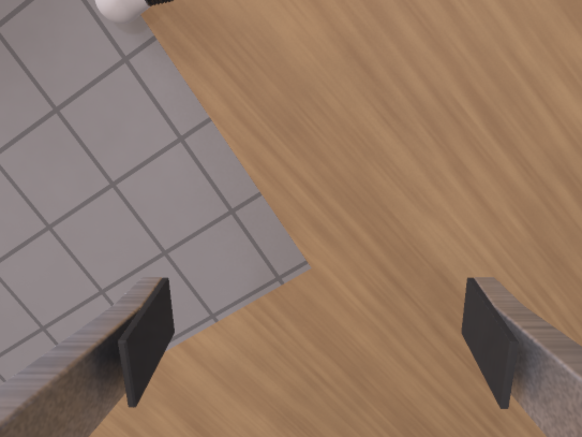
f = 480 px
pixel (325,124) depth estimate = 10.2 inches.
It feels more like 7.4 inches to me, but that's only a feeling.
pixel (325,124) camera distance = 10.2 inches.
